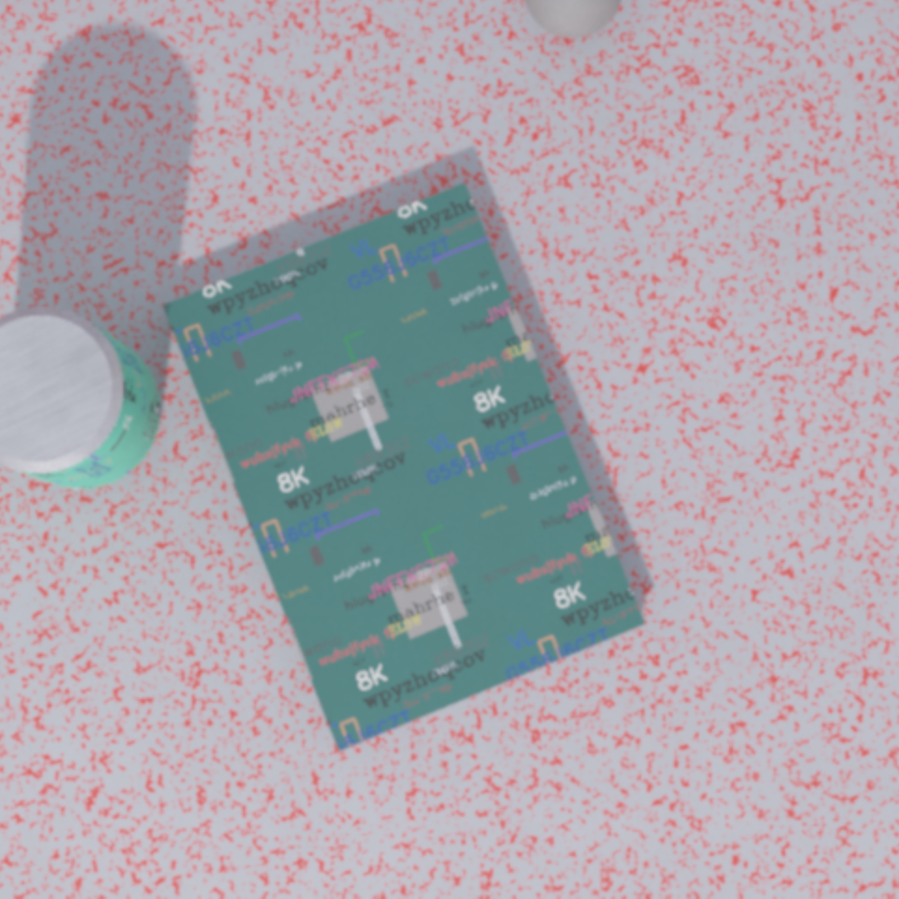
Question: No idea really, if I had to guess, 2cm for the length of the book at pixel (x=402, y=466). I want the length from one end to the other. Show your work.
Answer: Depth: about 155.4 cm
Opposite edges: (312, 245), (492, 687)
Size in the image = sqrt((492 - 312)^2 + (687 - 245)^2) = 477 px
Focal length: about 3680 px
Real size = depth * size in the image / focal length = 155.4 * 477 / 3680 = 20.1 cm
